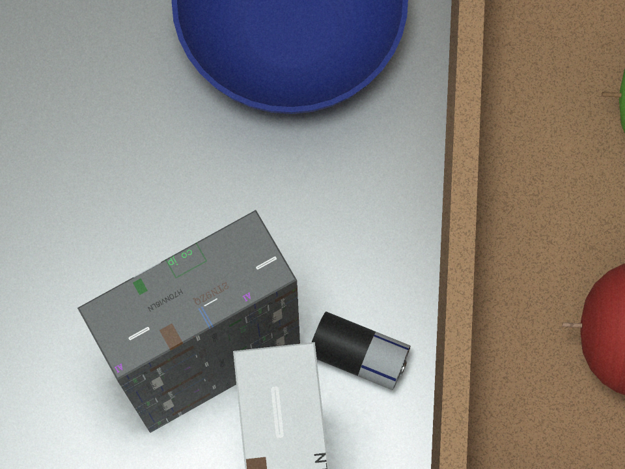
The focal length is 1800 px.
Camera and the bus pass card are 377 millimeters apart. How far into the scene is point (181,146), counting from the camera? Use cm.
101.6 cm.
